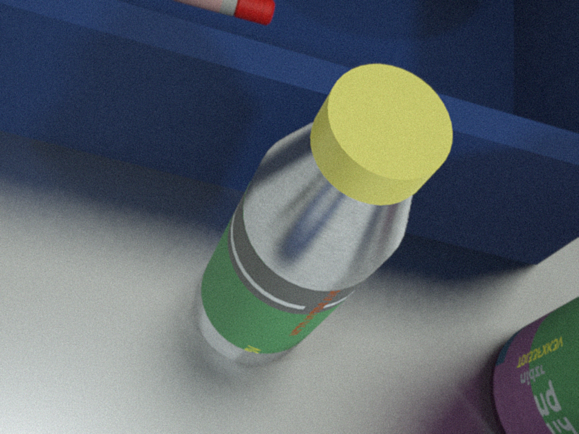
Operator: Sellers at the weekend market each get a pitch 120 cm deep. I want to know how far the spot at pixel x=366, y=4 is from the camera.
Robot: 37.2 cm
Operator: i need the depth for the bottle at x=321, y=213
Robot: 19.5 cm
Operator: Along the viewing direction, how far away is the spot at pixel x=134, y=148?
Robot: 29.9 cm
